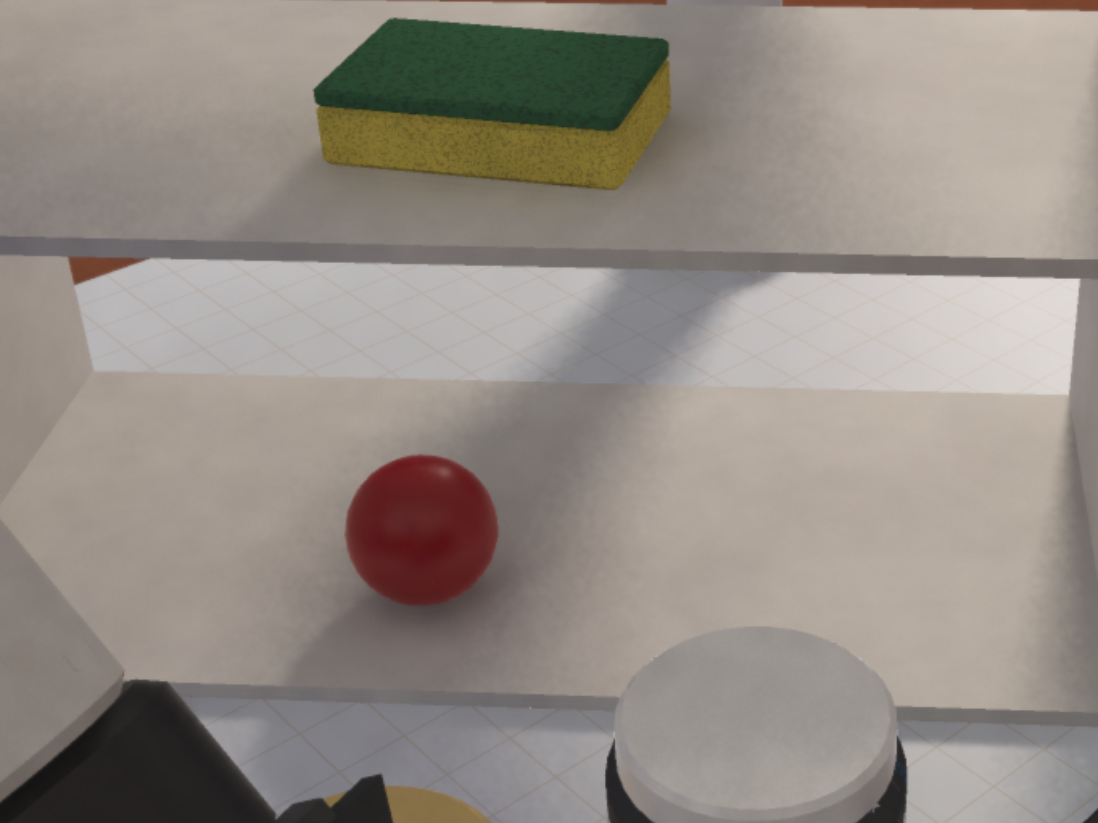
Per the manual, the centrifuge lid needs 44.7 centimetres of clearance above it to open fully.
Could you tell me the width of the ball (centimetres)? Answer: 5.5 centimetres
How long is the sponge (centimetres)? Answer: 11.6 centimetres
